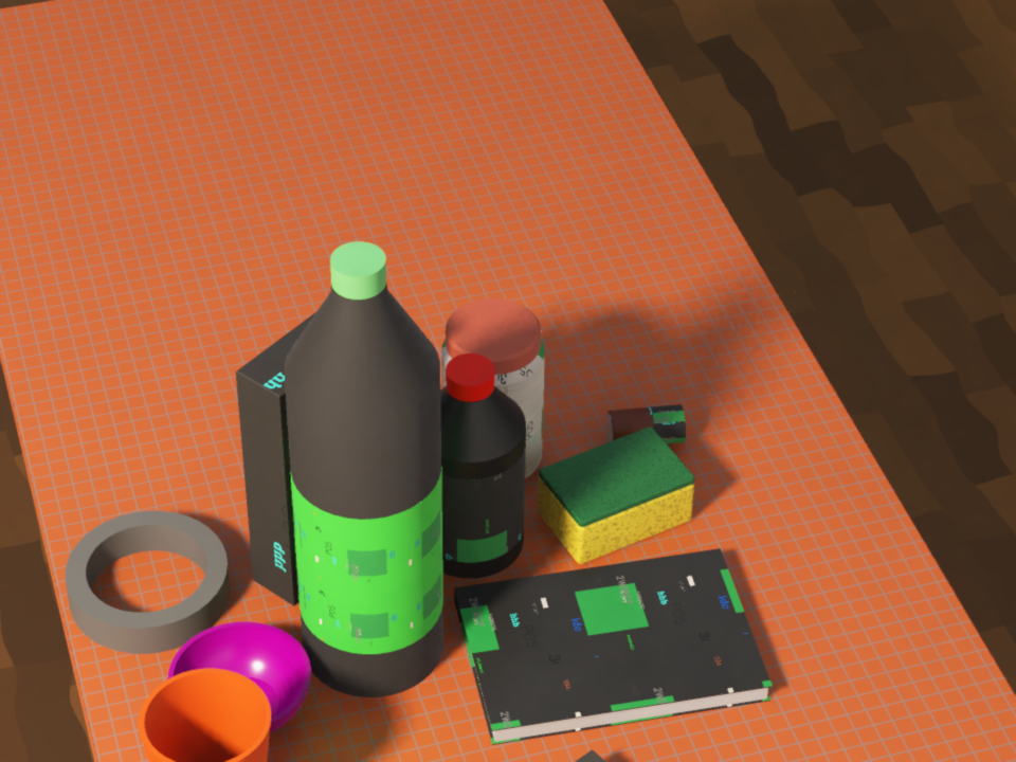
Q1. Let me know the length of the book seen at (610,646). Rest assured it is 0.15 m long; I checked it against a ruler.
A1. 0.15 m end to end.

